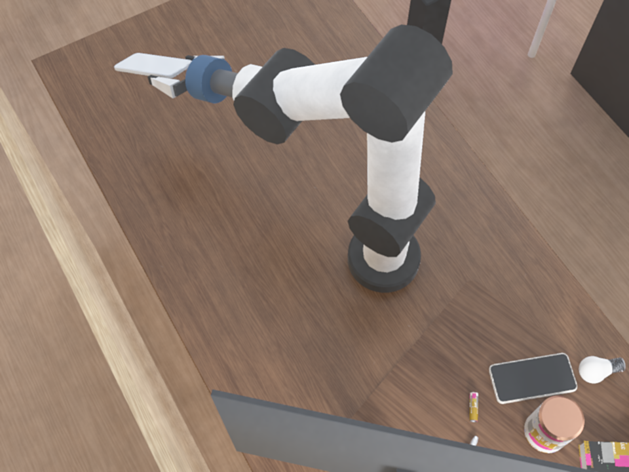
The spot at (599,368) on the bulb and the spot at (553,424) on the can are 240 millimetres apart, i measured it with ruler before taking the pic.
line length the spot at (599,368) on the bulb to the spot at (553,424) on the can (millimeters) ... 240
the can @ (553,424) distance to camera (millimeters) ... 1784
